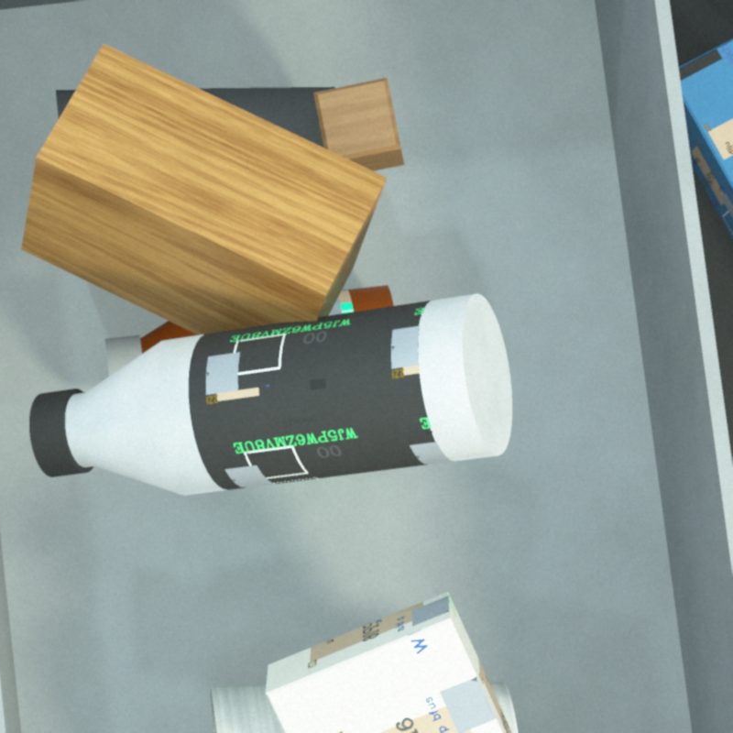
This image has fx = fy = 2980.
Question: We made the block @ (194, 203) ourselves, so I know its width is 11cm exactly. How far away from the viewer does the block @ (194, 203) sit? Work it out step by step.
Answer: True size ≈ 11.0 cm, as given
Endpoints: (46, 139), (345, 281)
Size in the image = √((345 - 46)² + (281 - 139)²) = 331 px
Distance from the camera = focal length · true size / size in the image = 2980 · 11.0 / 331 = 99.0 cm
